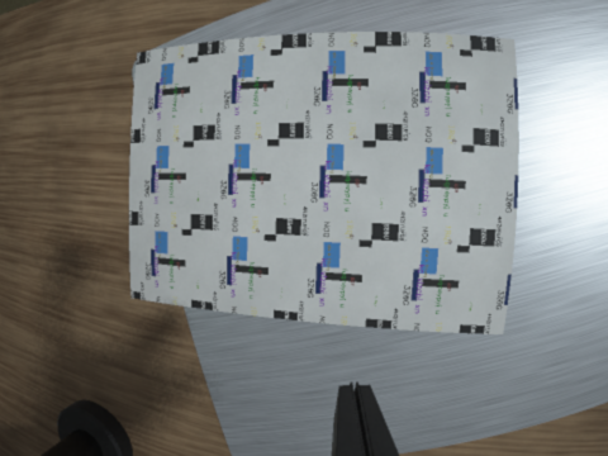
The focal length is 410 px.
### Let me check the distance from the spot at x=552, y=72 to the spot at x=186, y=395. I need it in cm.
39 centimeters

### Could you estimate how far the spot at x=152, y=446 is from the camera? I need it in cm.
34 centimeters

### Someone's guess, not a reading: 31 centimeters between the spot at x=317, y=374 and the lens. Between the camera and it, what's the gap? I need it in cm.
30 centimeters

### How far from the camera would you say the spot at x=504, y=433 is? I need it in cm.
27 centimeters

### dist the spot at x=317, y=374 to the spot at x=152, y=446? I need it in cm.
19 centimeters

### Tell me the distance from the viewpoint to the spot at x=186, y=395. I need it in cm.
32 centimeters

